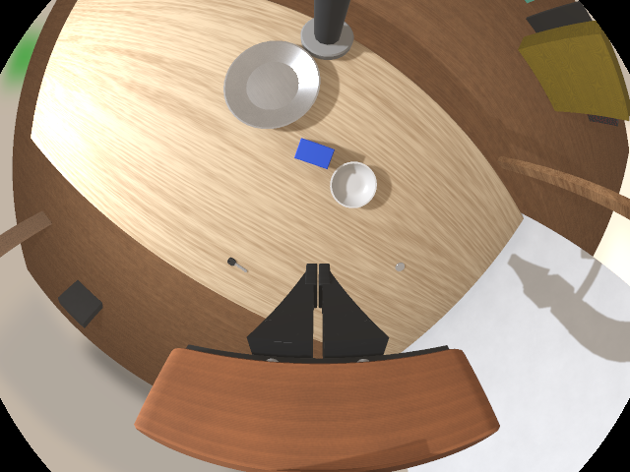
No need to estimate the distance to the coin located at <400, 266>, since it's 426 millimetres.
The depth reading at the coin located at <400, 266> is 426 millimetres.
